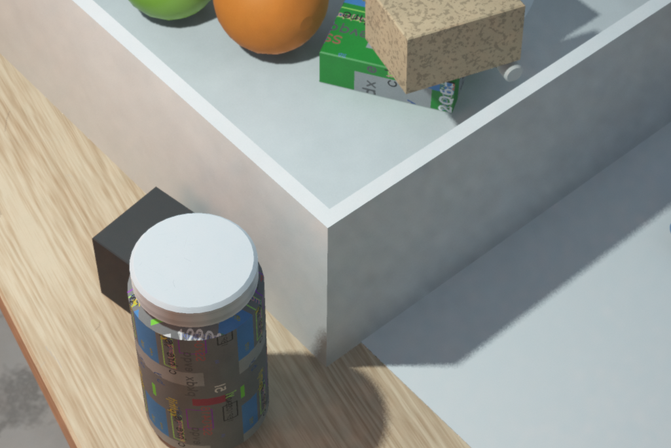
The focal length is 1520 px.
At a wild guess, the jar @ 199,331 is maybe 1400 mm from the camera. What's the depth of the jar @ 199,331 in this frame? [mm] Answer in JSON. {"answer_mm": 722}
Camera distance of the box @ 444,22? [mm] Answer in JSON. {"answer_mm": 847}
